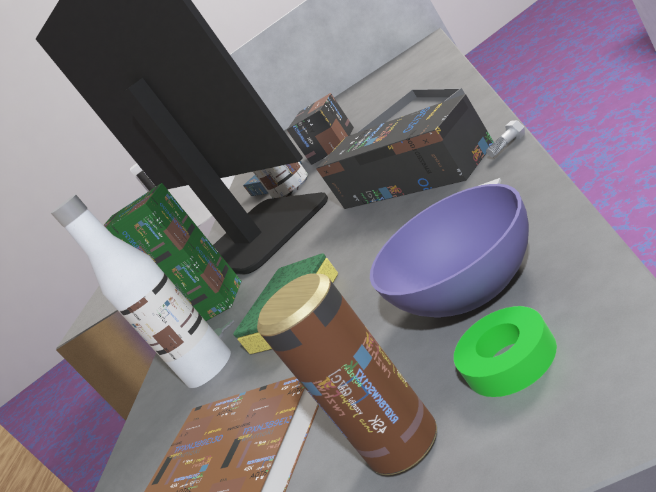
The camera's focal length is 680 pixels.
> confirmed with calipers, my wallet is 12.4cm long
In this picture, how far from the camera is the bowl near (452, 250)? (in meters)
0.601 m.
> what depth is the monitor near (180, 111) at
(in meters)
0.905 m.
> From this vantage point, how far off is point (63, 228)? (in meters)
4.071 m.
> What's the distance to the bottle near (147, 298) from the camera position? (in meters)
0.683 m.
